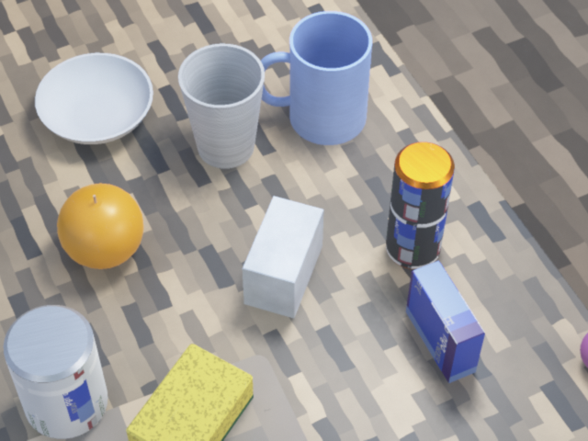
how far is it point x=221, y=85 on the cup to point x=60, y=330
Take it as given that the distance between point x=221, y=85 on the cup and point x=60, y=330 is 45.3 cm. 45.3 cm
